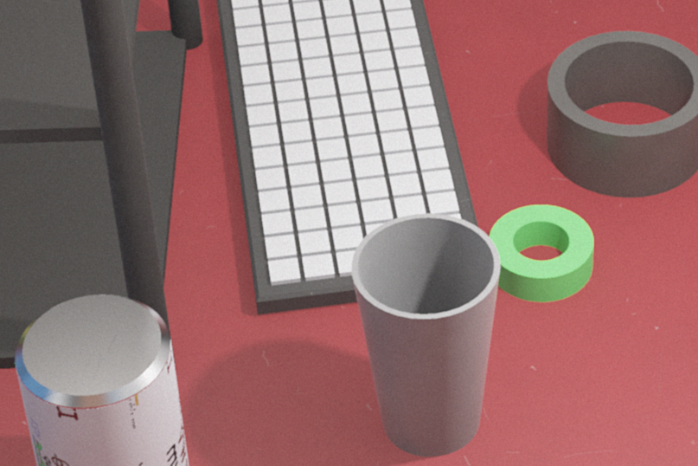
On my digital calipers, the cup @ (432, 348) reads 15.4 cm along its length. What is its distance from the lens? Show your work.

Real size ≈ 15.4 cm (given)
Edge pixels: (401, 449), (432, 213)
Apparent size = √((432 - 401)² + (449 - 213)²) = 238 px
Focal length ≈ 2250 px
Depth = focal length · real size / apparent size = 2250 · 15.4 / 238 = 145.6 cm
